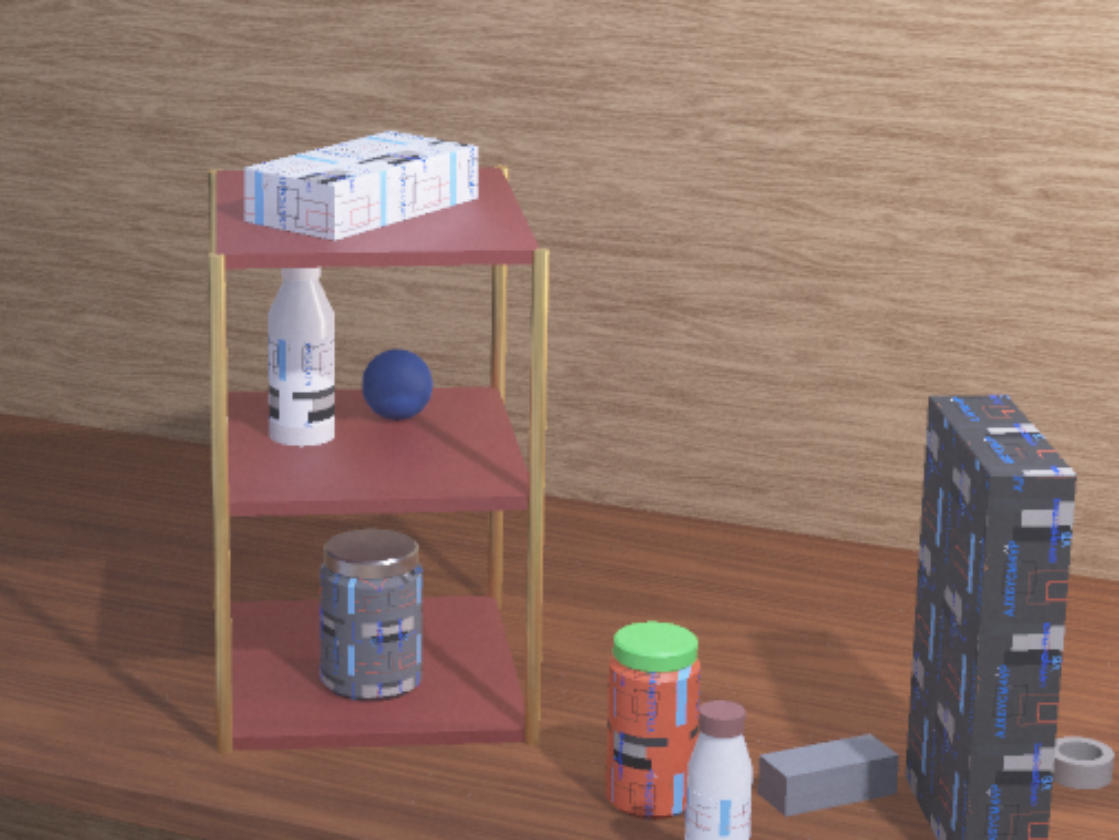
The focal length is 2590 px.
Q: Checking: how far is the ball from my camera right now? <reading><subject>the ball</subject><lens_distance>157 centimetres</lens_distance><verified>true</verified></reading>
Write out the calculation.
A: Depth = 157.0 cm, as given
There's nothing to calculate: the depth is 157.0 cm.
